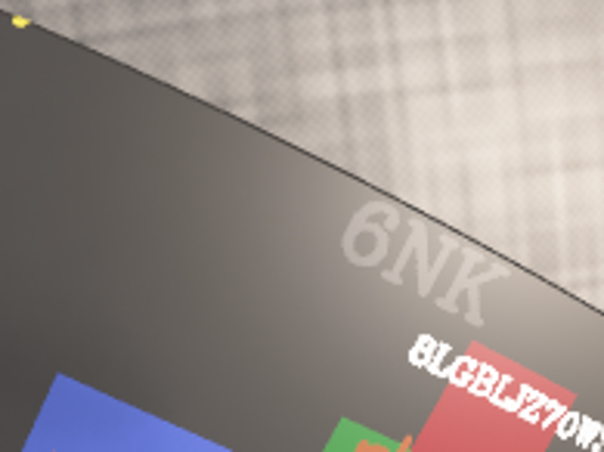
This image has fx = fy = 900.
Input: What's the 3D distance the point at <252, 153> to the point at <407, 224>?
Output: 3.3 cm
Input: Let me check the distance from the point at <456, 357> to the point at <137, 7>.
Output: 10.5 cm
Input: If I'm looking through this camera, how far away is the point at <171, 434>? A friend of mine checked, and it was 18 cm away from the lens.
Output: 18 cm
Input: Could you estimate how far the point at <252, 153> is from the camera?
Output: 17.4 cm
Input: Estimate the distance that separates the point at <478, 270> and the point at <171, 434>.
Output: 7.1 cm
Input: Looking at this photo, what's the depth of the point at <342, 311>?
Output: 18.1 cm
